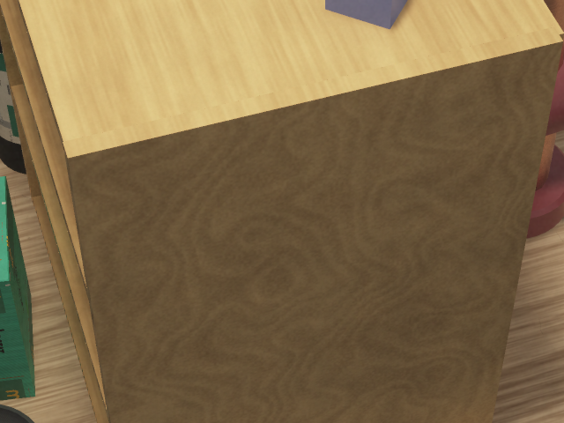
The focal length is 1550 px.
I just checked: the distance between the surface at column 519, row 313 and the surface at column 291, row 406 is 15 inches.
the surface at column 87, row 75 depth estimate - 46.4 inches
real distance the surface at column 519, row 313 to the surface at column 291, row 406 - 15 inches
